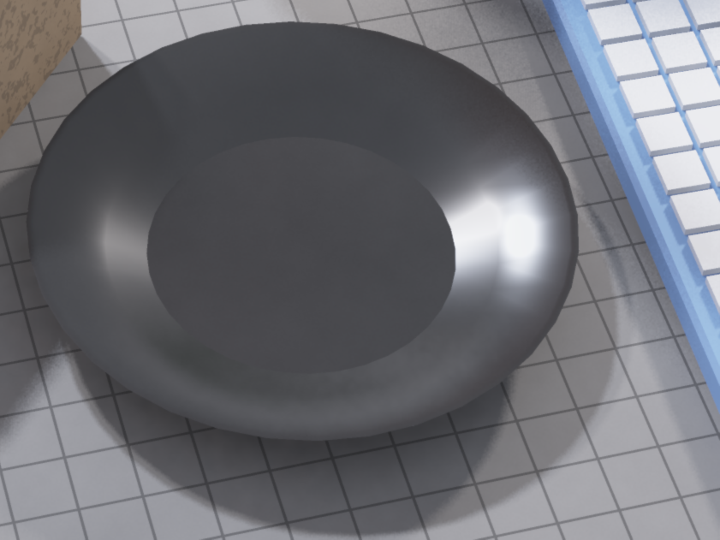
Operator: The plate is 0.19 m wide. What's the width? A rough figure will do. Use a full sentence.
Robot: Measured across, the plate comes to 0.19 m.
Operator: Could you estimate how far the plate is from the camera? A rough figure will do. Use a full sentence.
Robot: Along the camera's viewing axis, the plate is 1 m out.
